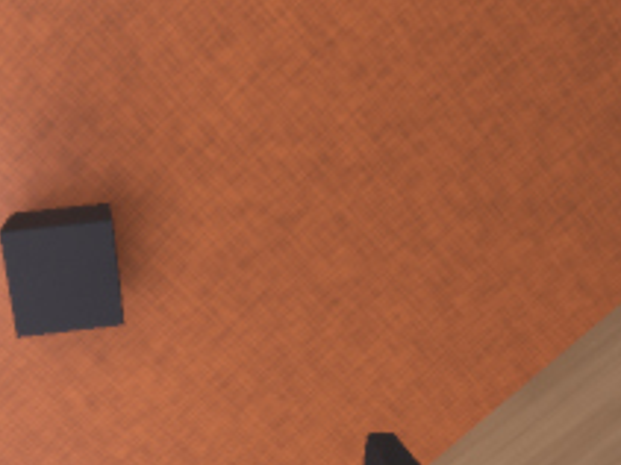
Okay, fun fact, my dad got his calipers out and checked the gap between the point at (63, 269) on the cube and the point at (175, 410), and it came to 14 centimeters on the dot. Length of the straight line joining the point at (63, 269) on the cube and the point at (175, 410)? 14 centimeters
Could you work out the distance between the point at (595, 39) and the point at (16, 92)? ~33.3 centimeters
